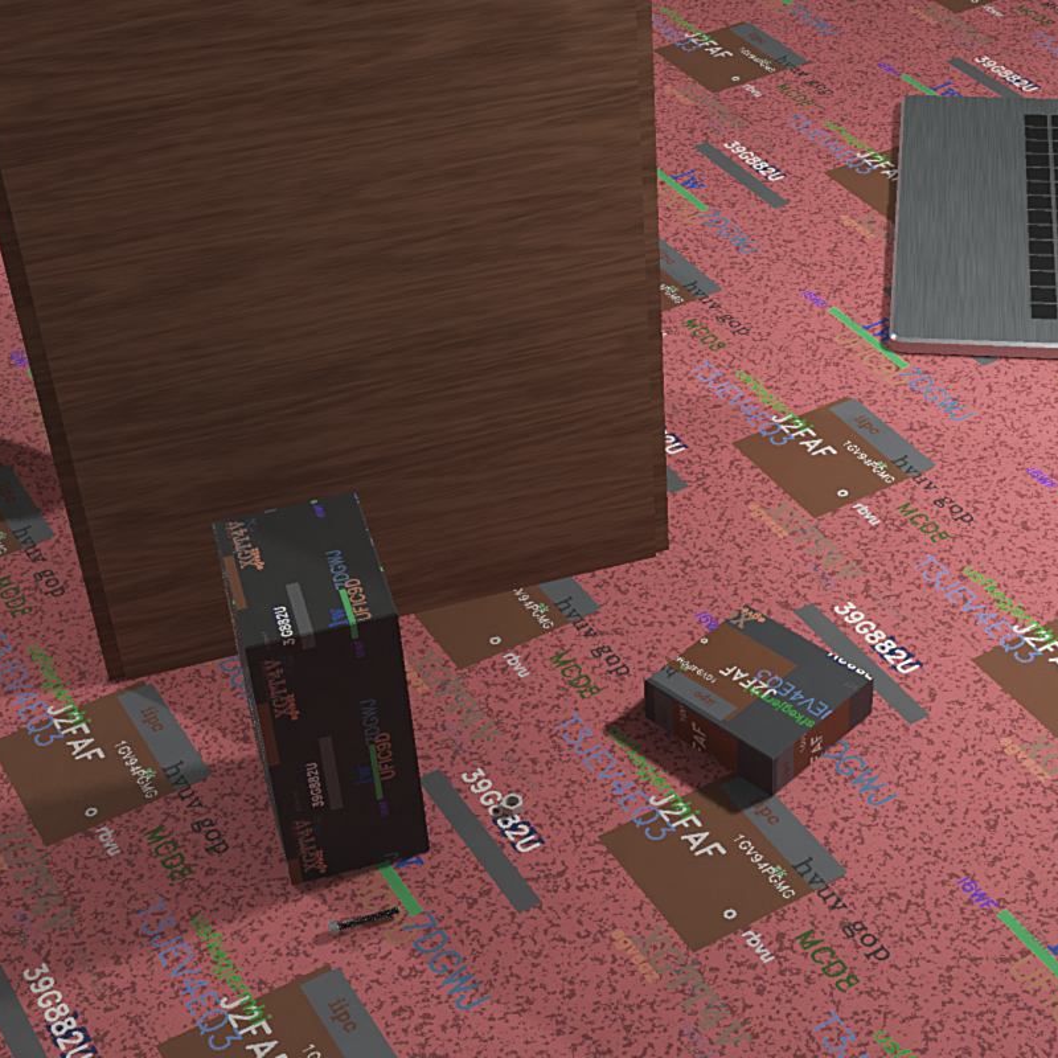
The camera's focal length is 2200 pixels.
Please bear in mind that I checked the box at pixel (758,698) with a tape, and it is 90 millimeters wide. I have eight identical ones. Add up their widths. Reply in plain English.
It works out to 720 millimeters.
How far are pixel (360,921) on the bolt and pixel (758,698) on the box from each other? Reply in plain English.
Straight line: 226 millimeters.
